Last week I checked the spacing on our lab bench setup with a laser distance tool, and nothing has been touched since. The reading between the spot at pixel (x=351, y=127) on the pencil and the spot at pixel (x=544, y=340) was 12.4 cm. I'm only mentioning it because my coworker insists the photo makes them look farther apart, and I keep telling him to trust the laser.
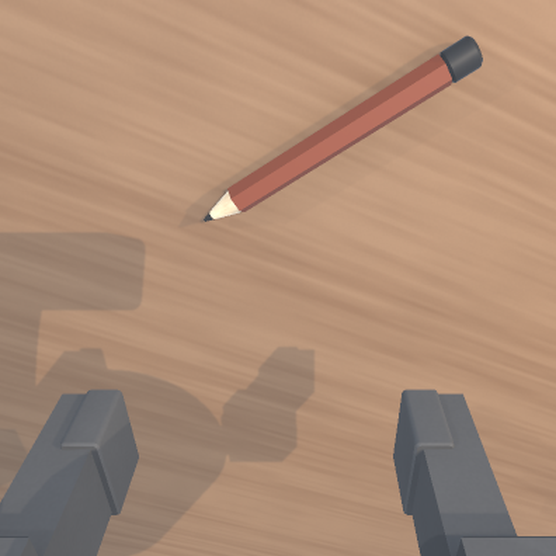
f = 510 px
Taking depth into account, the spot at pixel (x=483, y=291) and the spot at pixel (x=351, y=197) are 6.6 cm apart.
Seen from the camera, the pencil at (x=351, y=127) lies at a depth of 16 cm.
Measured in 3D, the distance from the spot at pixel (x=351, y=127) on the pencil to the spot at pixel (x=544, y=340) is 12.4 cm.
